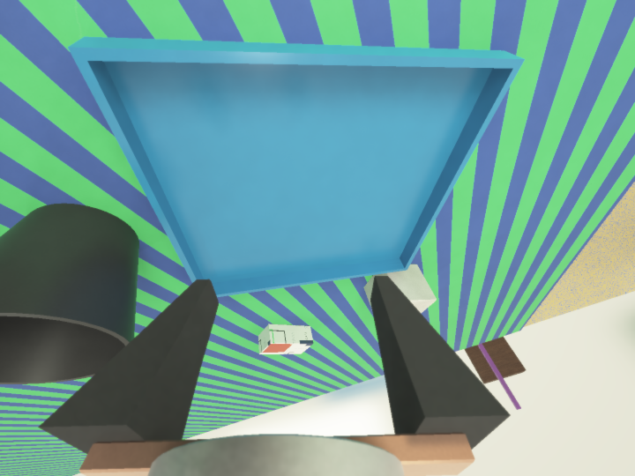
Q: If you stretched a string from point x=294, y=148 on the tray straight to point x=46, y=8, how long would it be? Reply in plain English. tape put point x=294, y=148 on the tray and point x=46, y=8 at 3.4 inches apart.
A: I get 3.4 inches.
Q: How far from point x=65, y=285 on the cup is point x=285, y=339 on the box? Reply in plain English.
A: It comes to 7.6 inches.
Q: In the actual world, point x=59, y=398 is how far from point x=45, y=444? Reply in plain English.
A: It comes to 9.6 inches.
